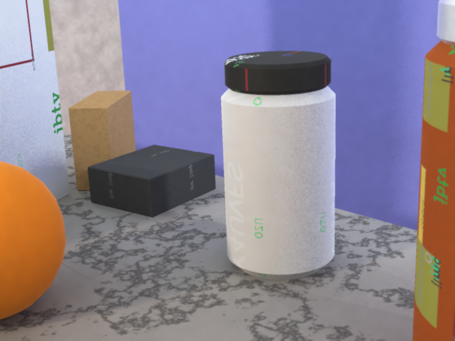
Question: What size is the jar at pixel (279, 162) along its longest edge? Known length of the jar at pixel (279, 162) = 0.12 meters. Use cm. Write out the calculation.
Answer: Physical size ≈ 12.0 cm (as stated)
There's nothing to calculate: the length is 12.0 cm.
